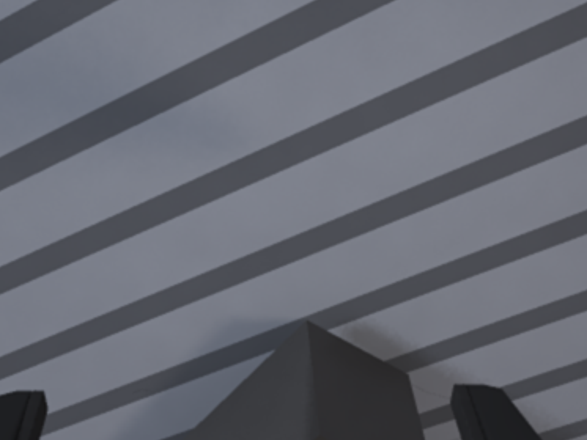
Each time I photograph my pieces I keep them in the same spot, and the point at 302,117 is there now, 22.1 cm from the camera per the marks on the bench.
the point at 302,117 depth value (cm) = 22.1
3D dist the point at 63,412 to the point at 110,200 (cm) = 10.9
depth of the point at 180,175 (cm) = 23
